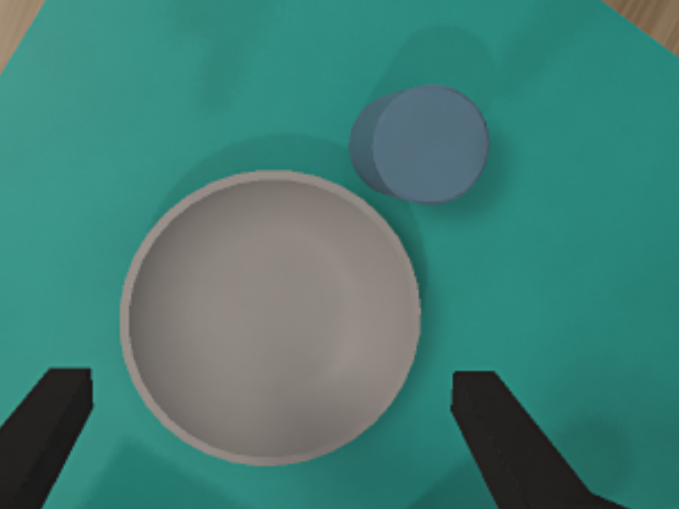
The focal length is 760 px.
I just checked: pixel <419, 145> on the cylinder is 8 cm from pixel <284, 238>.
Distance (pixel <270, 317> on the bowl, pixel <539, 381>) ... 14 cm.
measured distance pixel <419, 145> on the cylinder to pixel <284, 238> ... 8 cm.
